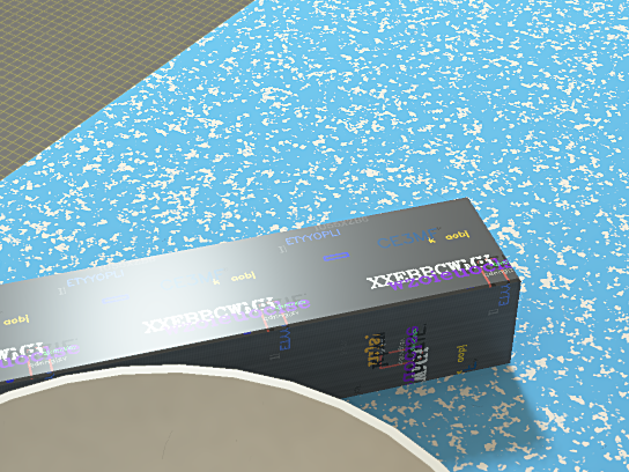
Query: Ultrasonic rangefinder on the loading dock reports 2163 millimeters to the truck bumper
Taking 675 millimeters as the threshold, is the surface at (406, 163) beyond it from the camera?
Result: no
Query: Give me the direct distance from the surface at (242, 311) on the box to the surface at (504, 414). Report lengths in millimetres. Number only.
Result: 90
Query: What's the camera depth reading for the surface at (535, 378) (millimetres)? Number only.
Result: 459
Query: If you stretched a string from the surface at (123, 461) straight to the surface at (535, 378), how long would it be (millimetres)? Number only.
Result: 143
